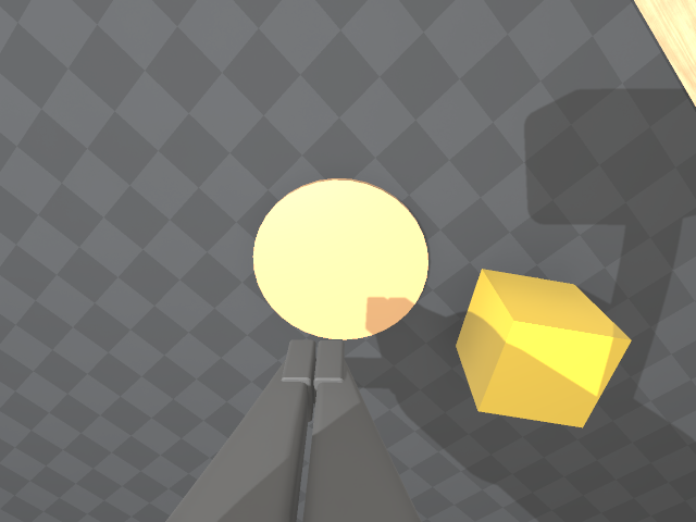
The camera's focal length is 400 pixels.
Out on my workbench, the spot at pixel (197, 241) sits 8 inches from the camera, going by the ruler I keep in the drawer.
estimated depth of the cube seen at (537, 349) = 6.4 inches
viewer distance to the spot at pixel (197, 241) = 8 inches
